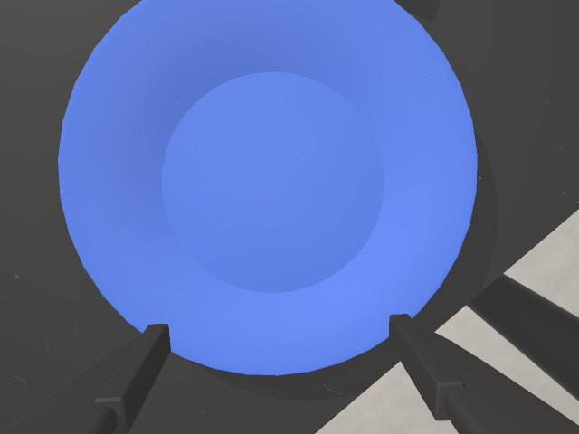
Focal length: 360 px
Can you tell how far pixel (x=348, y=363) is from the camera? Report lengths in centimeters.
25.1 centimetres.
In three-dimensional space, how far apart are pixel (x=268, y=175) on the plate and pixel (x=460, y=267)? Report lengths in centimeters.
14.3 centimetres.
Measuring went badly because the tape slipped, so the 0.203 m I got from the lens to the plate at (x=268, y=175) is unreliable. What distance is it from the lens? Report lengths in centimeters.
21.3 centimetres.
